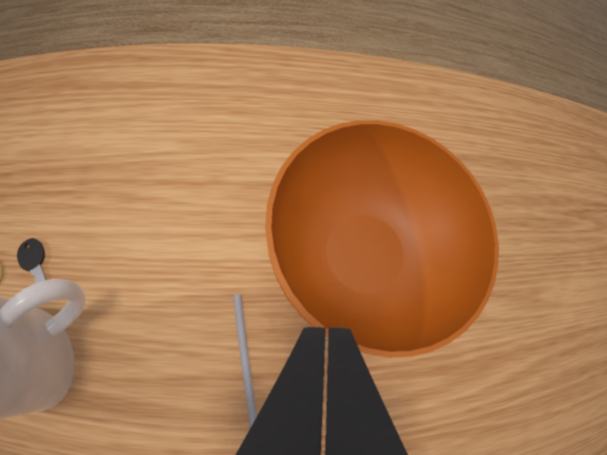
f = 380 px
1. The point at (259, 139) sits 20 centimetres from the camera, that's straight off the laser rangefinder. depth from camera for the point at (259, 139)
20 centimetres
